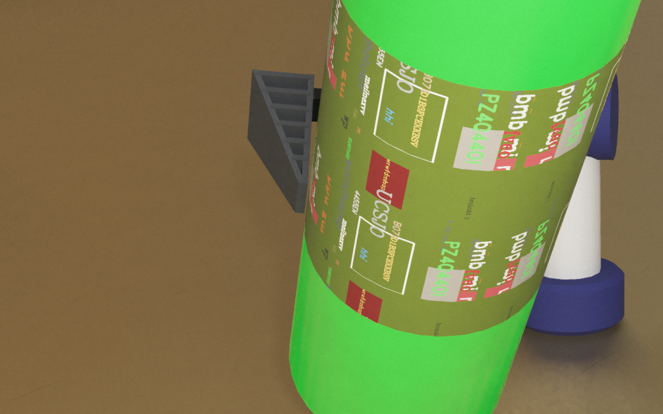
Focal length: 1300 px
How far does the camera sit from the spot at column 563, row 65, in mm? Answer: 352 millimeters.
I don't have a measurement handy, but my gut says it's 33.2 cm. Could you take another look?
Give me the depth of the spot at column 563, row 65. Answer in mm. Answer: 352 millimeters.
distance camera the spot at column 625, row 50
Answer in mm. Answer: 1958 millimeters.
